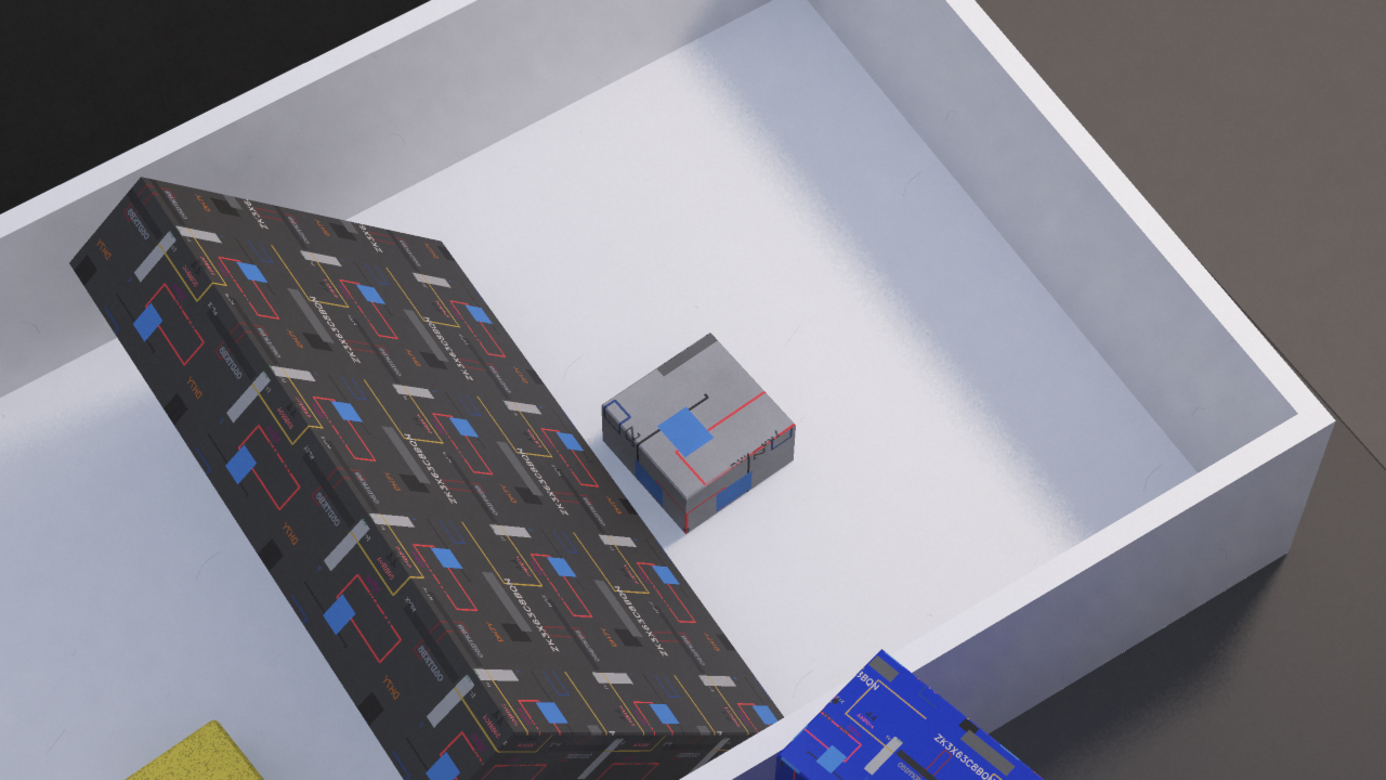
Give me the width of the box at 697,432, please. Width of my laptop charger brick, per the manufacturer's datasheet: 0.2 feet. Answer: About 0.2 feet.
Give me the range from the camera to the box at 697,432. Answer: About 4.8 feet.
